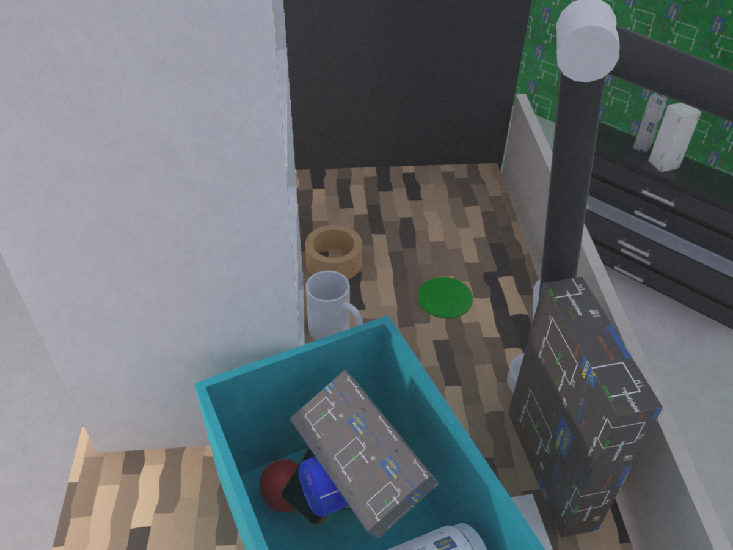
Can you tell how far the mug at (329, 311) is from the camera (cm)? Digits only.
111.5

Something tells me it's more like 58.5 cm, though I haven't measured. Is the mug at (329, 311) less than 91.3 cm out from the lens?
no

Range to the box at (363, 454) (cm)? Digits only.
79.3

